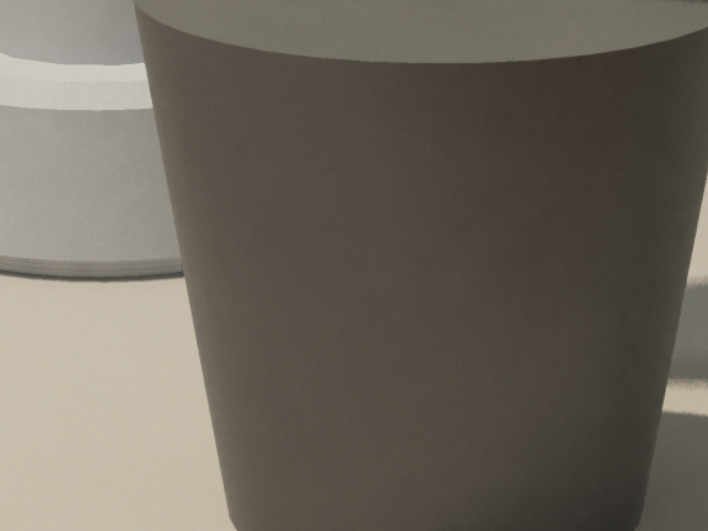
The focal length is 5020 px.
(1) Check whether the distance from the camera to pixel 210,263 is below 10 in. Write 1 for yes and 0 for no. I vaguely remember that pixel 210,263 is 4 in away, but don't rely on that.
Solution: 0
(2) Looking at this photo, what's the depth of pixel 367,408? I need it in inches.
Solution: 28 in from the camera.
